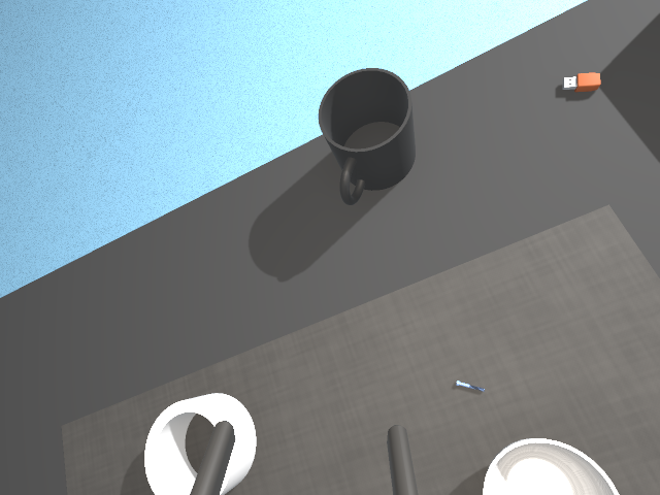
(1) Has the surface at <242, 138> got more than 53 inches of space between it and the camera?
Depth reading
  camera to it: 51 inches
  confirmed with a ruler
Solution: no
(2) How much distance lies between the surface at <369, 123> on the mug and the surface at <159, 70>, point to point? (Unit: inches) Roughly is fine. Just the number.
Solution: 57
